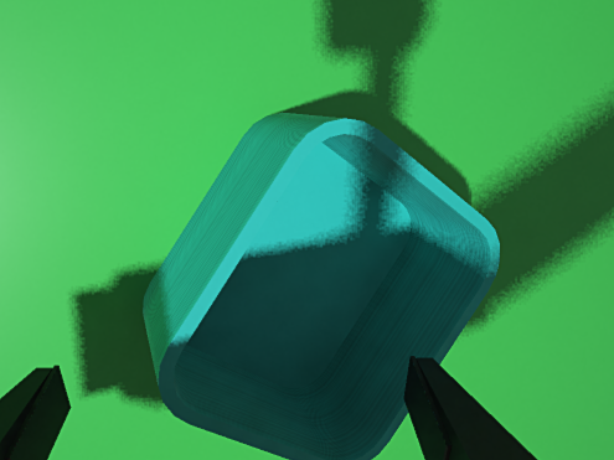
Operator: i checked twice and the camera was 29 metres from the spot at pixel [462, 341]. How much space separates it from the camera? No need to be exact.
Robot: I think there's been a mix-up: it looks like 0.25 metres, not 29 metres.
